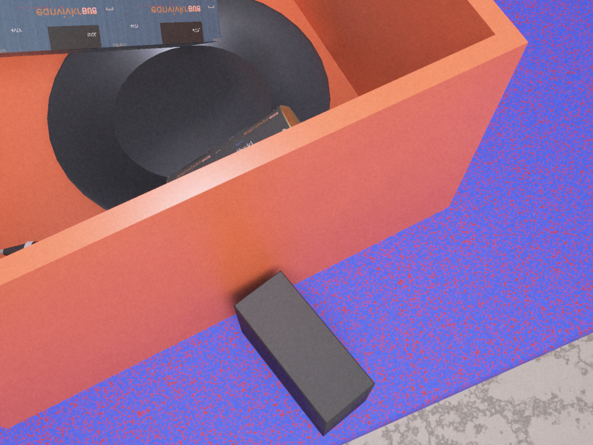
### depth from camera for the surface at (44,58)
Roughly 64 cm.

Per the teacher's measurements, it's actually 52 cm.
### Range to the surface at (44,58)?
52 cm.

